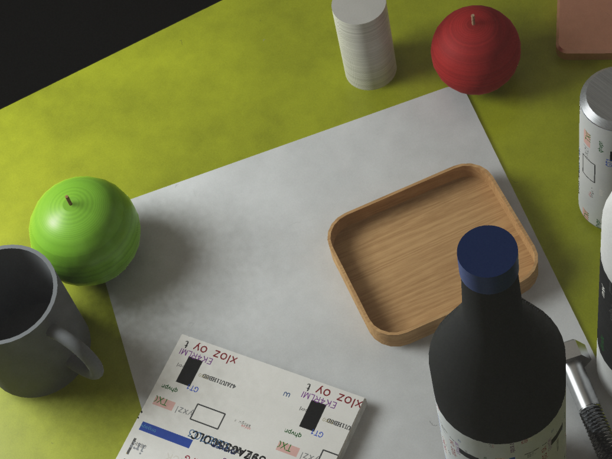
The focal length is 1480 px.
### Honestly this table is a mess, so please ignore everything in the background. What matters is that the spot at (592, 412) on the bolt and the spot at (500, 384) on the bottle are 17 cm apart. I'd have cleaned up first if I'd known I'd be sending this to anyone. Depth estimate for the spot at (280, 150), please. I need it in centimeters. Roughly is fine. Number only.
94

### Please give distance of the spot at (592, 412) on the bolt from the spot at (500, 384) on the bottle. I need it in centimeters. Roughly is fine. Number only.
17

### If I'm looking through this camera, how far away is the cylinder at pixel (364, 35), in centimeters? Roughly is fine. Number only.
91

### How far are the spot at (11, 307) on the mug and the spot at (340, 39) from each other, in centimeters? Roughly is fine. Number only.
26

